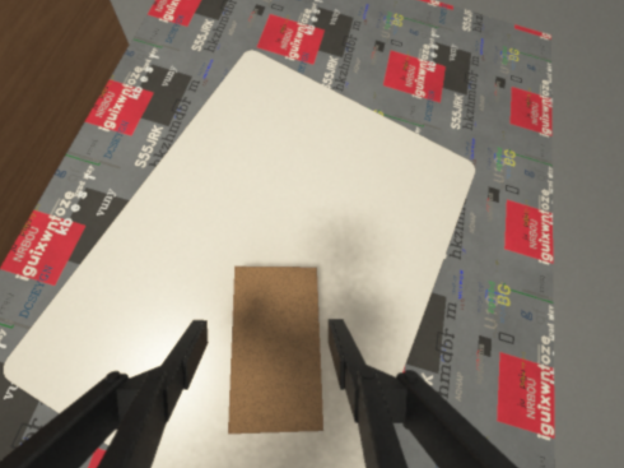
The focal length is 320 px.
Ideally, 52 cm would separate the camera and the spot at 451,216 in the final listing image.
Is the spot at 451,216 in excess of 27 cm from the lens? yes
